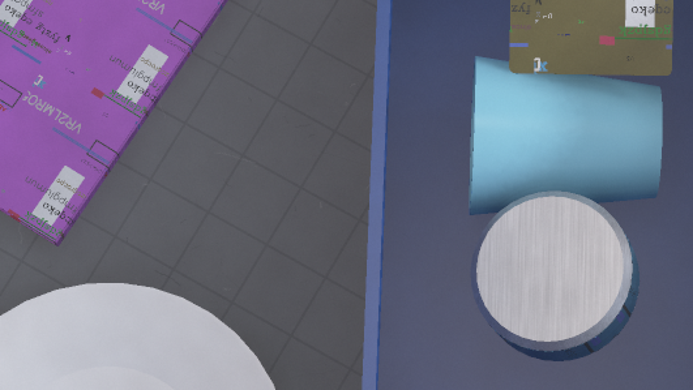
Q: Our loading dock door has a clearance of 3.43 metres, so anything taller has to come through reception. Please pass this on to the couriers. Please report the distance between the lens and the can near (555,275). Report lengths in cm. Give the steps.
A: True span ≈ 8.9 cm
Opposite edges: (495, 215), (616, 336)
Span in the image = sqrt((616 - 495)^2 + (336 - 215)^2) = 171 px
Focal length ≈ 2860 px
Depth = focal length * true span / span in the image = 2860 * 8.9 / 171 = 148.9 cm
